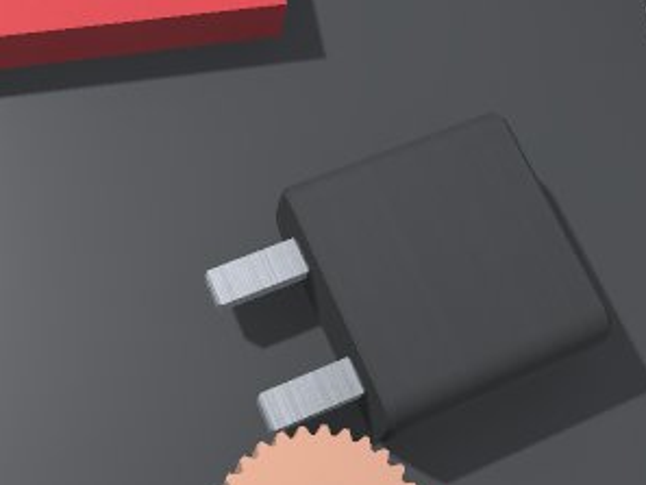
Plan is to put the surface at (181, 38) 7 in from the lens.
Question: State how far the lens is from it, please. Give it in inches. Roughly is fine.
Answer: 9 in

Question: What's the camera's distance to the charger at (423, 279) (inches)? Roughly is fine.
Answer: 8 in

